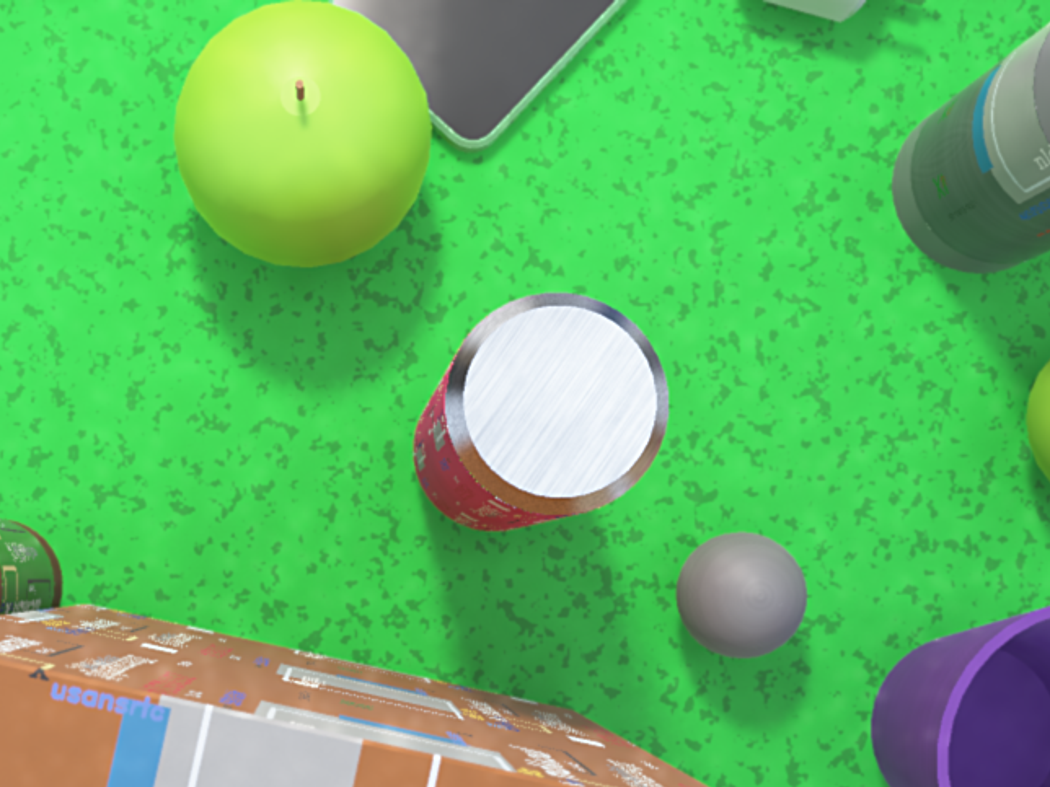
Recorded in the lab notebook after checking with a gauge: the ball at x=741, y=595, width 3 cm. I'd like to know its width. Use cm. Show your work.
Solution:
Real size = 3.0 cm (your figure)
There's nothing to calculate: the width is 3.0 cm.
